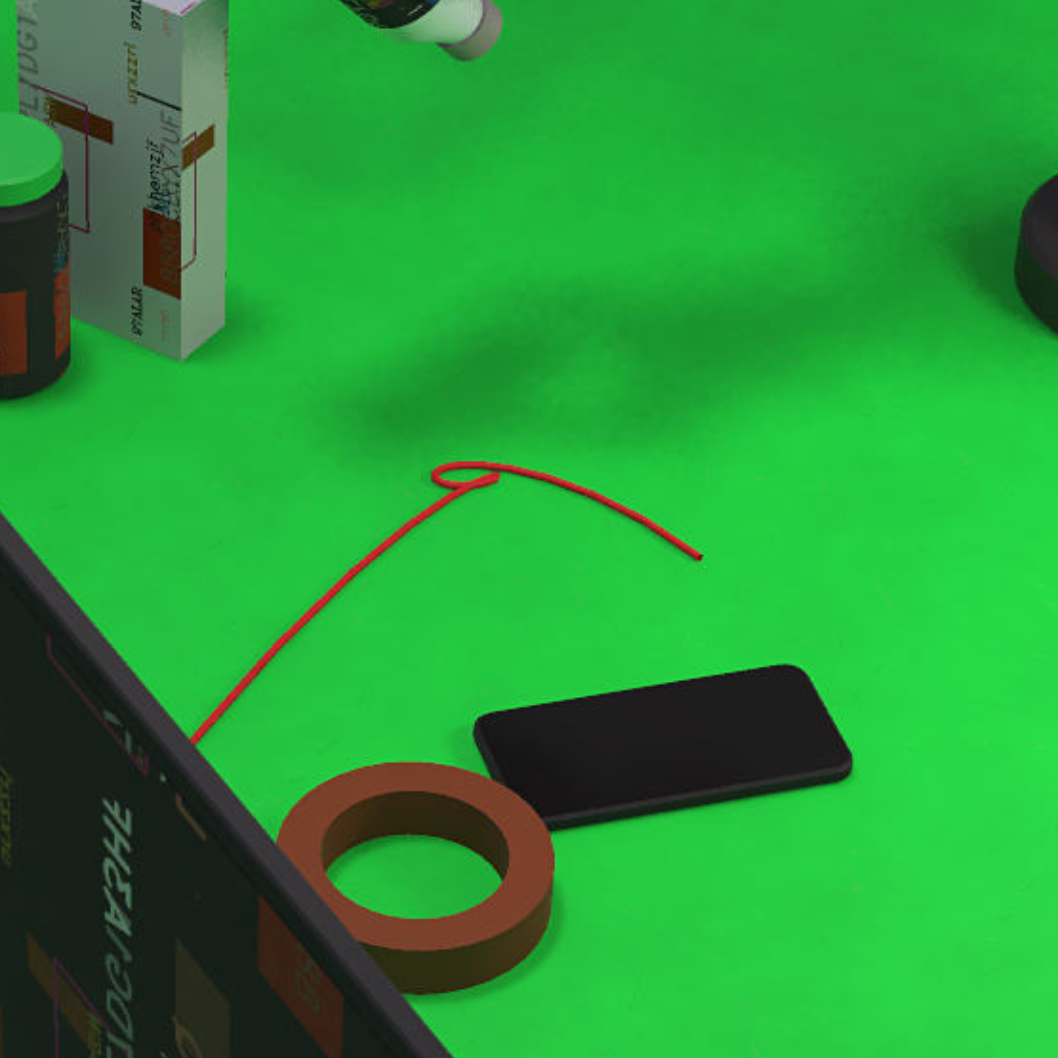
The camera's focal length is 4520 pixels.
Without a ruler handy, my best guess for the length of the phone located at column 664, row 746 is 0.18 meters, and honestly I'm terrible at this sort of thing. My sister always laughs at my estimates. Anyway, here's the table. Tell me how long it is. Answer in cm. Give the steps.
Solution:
Depth ≈ 188.8 cm
Edge pixels: (491, 776), (831, 719)
Apparent span = √((831 - 491)² + (776 - 719)²) = 345 px
True span = depth × apparent span / focal length = 188.8 × 345 / 4520 = 14.4 cm
